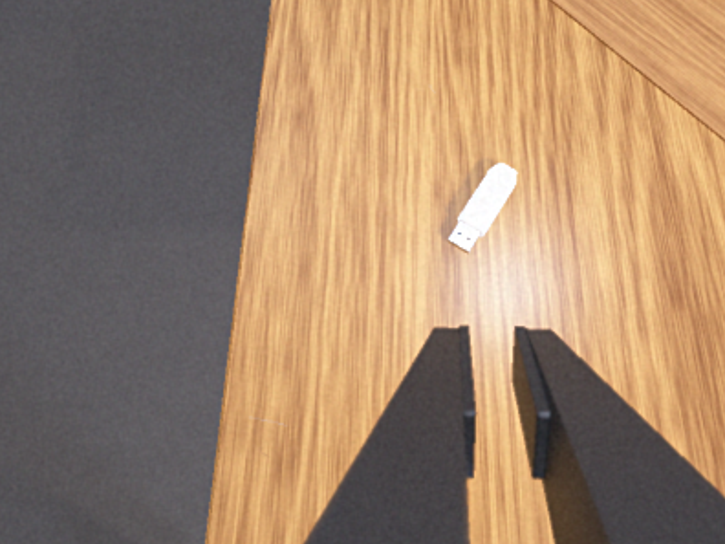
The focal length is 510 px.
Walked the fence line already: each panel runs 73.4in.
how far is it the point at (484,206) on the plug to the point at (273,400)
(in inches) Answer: Looks like 5.4in.
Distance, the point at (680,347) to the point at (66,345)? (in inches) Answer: It comes to 40in.
